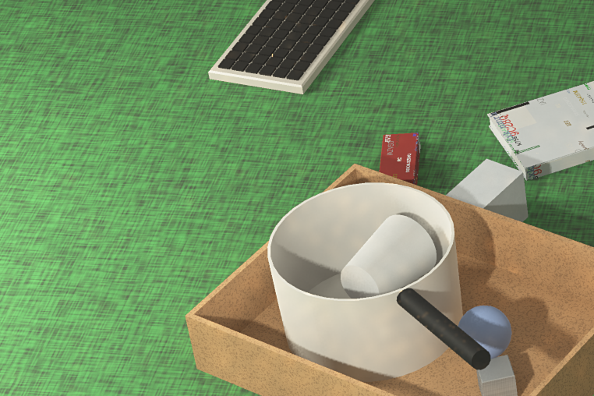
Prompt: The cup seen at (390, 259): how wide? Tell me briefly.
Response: The width of the cup seen at (390, 259) is 0.06 meters.

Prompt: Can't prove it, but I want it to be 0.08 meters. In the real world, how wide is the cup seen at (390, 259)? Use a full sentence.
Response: The true width of the cup seen at (390, 259) is 0.06 meters.

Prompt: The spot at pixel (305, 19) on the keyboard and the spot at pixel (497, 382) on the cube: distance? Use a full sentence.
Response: The vector from the spot at pixel (305, 19) on the keyboard to the spot at pixel (497, 382) on the cube has a length of 0.77 meters.

